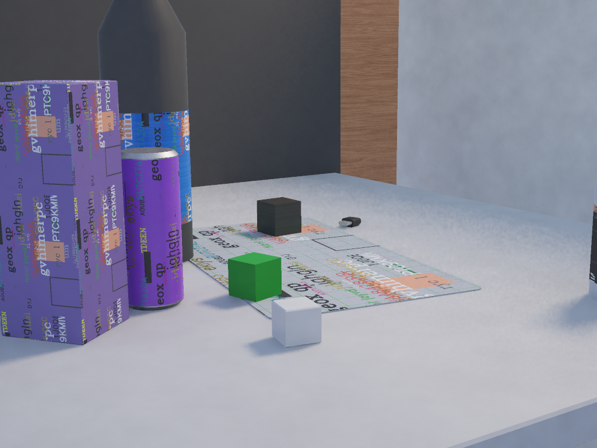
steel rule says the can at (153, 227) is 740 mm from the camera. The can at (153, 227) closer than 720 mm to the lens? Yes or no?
No
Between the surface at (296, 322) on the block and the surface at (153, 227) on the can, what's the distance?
I get 165 mm.
